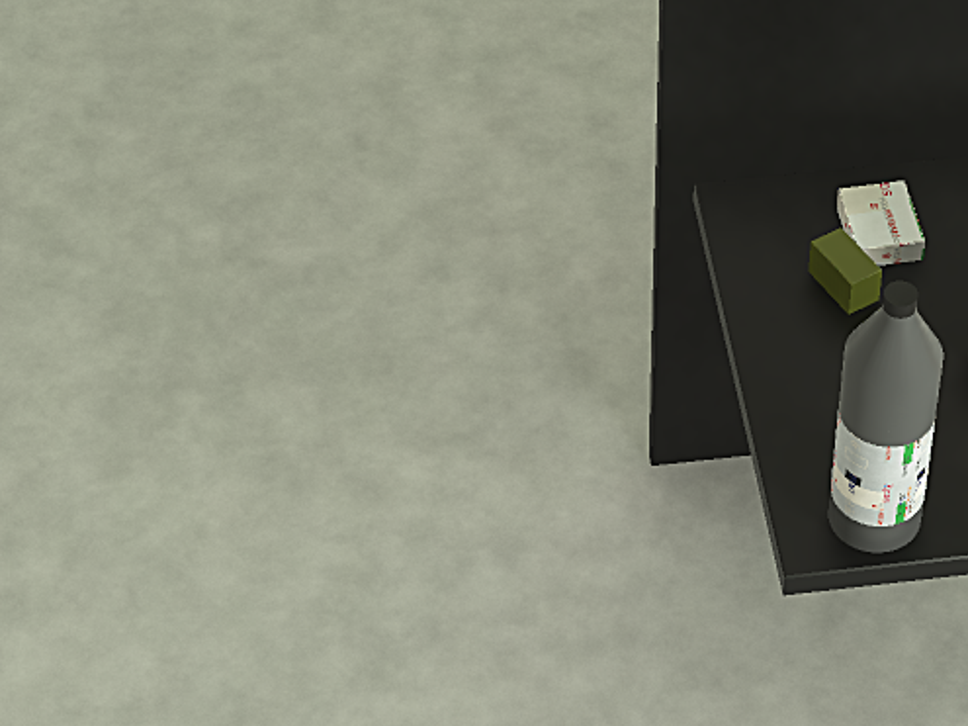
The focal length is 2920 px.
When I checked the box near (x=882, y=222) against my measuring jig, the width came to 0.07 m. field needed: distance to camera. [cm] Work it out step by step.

Physical size = 7.0 cm (as stated)
Endpoints: (846, 228), (916, 220)
Size in the image = sqrt((916 - 846)**2 + (228 - 220)**2) = 70 px
Depth = focal length * physical size / size in the image = 2920 * 7.0 / 70 = 292.0 cm
